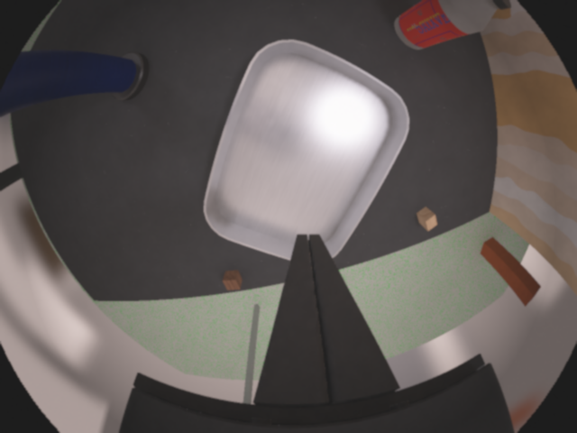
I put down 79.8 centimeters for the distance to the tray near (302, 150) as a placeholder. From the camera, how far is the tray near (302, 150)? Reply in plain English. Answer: Its depth is about 28 centimeters.
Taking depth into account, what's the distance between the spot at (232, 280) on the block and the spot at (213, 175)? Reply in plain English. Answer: I'd say 22 centimeters.
